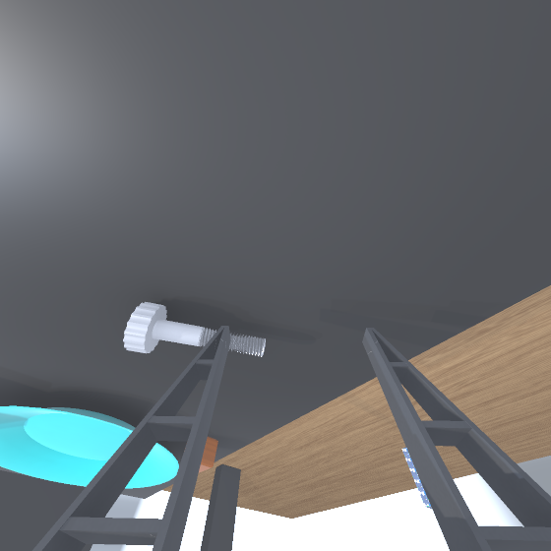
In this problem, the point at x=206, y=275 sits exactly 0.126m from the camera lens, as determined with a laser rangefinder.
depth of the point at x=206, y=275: 0.126m
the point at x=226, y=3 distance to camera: 0.069m
